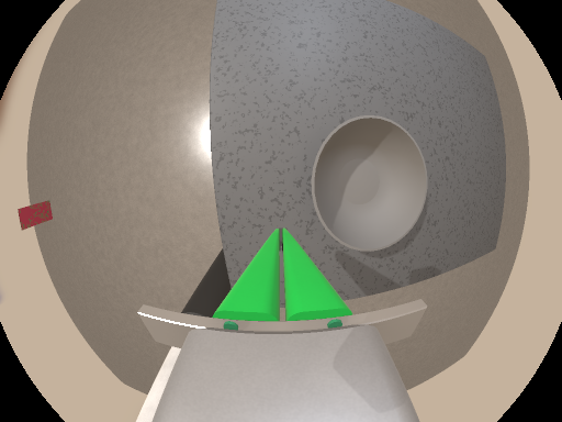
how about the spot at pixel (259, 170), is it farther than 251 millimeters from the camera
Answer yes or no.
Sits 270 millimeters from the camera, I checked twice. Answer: yes
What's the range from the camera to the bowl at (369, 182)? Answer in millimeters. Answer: 272
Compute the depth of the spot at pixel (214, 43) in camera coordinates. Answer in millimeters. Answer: 218
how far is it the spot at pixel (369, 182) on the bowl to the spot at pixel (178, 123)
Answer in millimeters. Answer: 1426
